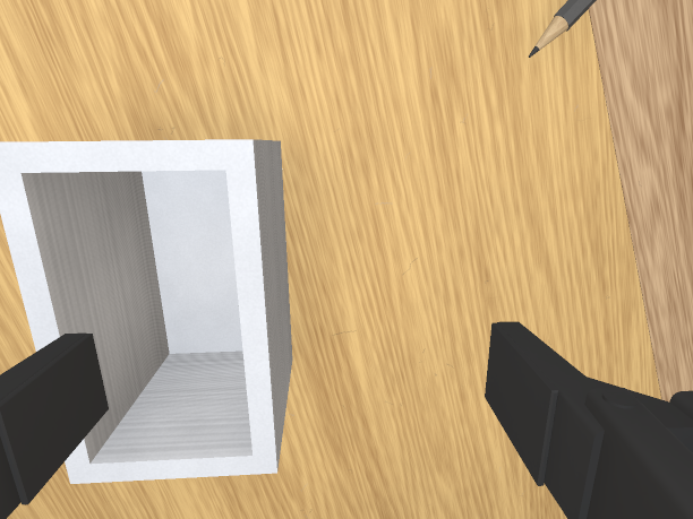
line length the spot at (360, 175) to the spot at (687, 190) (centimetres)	14.6
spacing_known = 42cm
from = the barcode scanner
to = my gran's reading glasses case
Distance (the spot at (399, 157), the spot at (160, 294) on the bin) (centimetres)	11.8
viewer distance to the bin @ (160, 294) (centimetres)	17.5
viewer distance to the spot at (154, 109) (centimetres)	15.8
